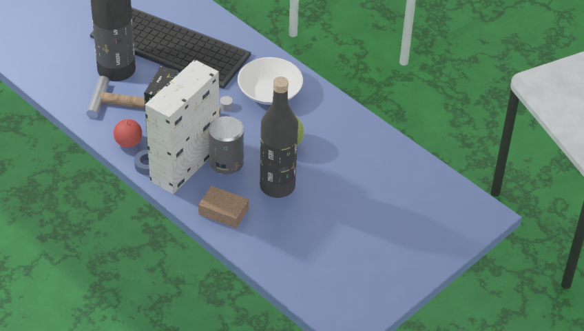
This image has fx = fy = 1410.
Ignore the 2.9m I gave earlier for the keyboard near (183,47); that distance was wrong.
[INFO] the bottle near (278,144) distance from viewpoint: 2.86m
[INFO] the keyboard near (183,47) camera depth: 3.27m
